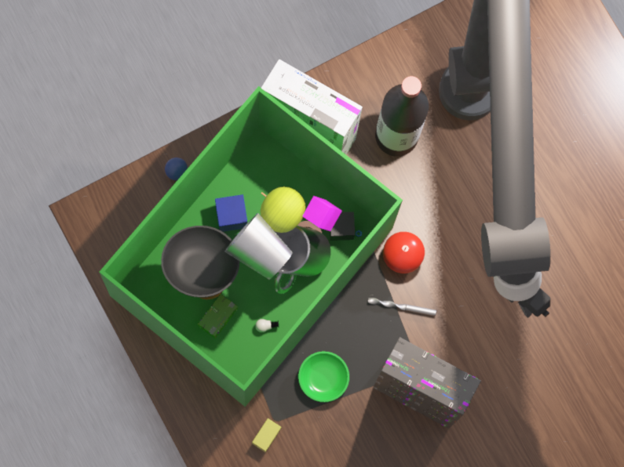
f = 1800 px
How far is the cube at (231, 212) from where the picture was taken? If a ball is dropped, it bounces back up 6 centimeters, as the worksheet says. 306 centimeters.
